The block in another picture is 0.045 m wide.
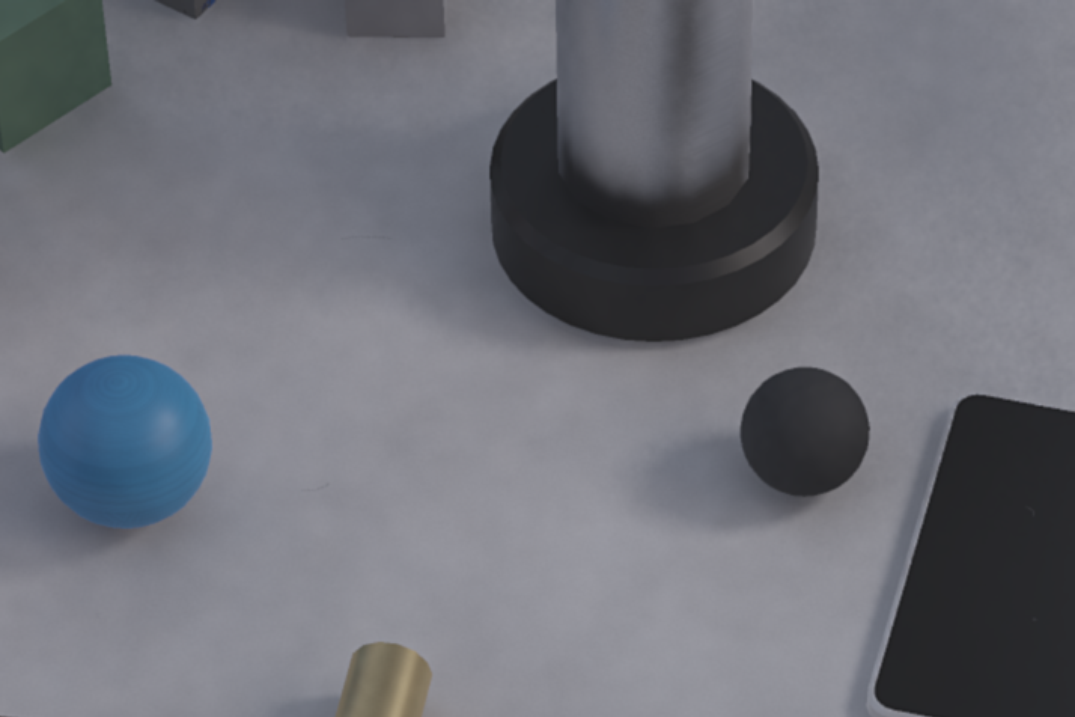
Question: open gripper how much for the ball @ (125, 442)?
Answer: 0.06 m

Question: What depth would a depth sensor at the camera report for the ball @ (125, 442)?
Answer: 1.52 m

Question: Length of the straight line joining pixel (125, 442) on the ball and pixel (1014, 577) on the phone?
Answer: 0.29 m

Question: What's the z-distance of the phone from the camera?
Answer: 1.54 m

